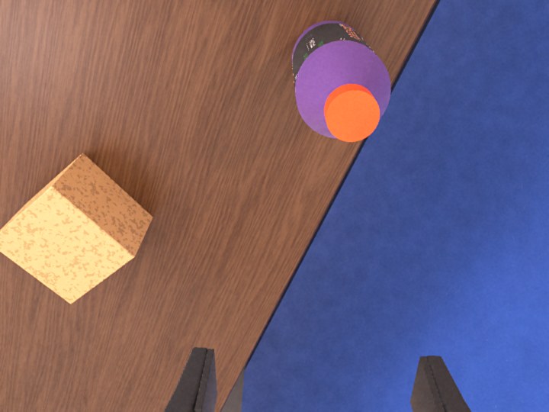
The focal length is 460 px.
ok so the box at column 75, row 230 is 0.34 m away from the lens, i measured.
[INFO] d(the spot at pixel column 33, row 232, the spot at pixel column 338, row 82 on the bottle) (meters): 0.25
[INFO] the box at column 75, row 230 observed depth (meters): 0.34
